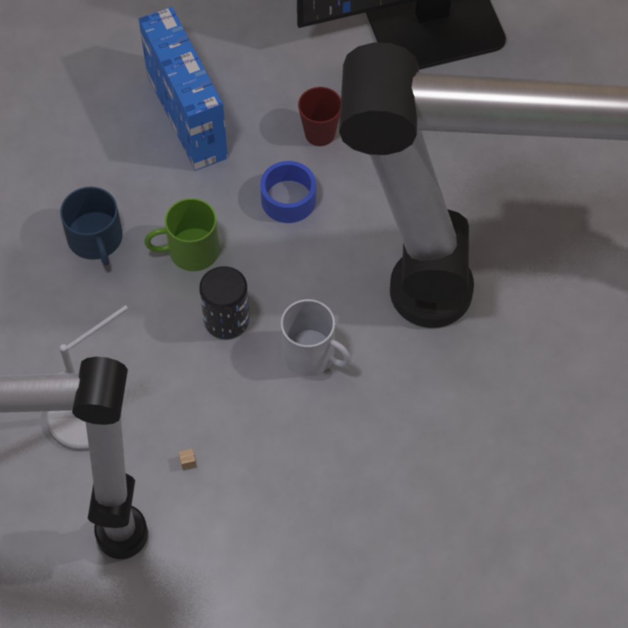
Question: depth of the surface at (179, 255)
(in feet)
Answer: 8.3 ft

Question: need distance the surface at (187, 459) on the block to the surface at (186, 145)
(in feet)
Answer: 1.9 ft

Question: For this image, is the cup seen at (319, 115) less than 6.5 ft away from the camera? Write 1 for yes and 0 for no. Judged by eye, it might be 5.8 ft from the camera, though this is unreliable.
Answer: 0

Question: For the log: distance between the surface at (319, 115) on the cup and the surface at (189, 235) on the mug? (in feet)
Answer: 1 ft

